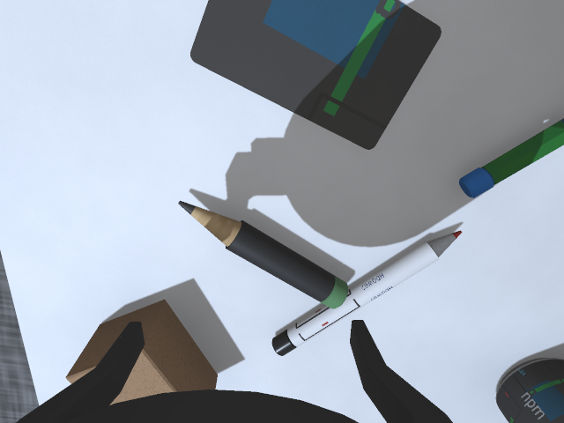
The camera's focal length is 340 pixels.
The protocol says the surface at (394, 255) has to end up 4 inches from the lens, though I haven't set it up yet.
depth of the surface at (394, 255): 6.8 inches
